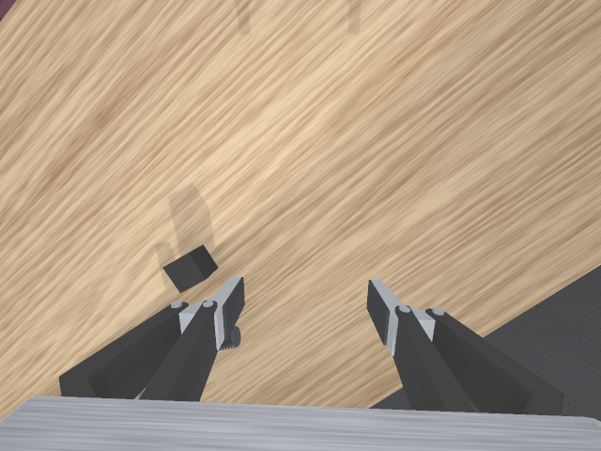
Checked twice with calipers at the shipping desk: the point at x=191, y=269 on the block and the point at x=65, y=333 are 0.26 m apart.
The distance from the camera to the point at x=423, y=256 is 0.294 m.
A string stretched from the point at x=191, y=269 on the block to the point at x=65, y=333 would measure 0.26 m.
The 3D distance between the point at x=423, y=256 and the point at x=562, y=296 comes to 0.772 m.
